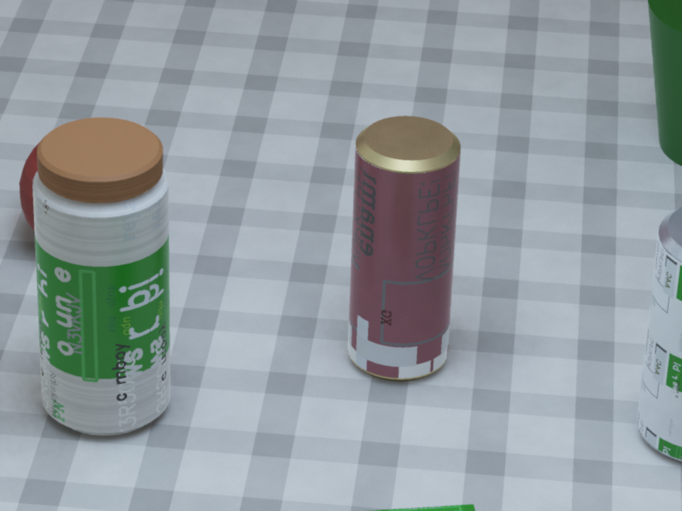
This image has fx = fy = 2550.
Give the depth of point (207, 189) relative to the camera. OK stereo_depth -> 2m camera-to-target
2m.
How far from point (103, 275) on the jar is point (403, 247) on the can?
~0.21m.
